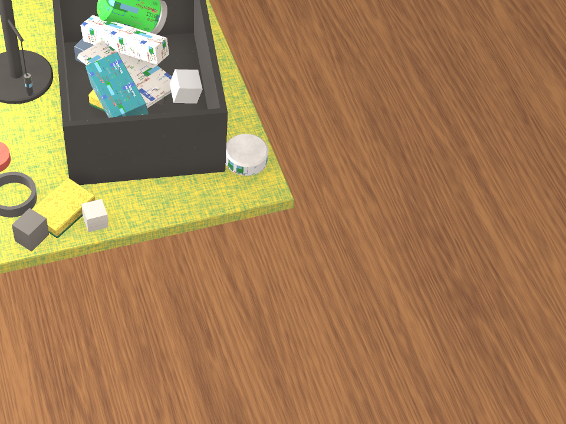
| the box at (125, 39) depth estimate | 2.3 meters. |
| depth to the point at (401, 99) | 3.7 meters. |
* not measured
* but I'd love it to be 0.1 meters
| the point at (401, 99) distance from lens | 3.7 meters. |
